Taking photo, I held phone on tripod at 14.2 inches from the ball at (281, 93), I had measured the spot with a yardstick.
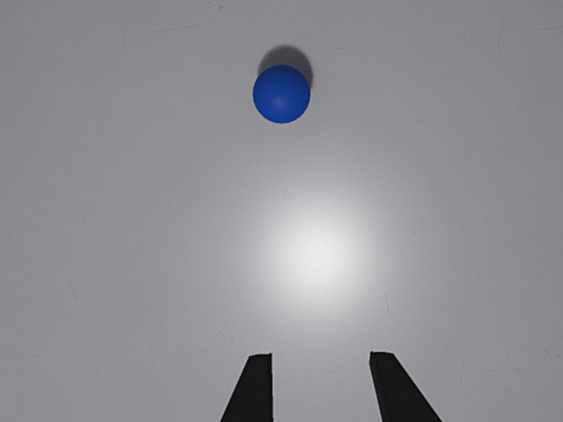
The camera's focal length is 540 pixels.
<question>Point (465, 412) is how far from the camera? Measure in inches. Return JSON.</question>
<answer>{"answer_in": 18.3}</answer>
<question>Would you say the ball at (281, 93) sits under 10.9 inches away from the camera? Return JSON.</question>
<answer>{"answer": false}</answer>
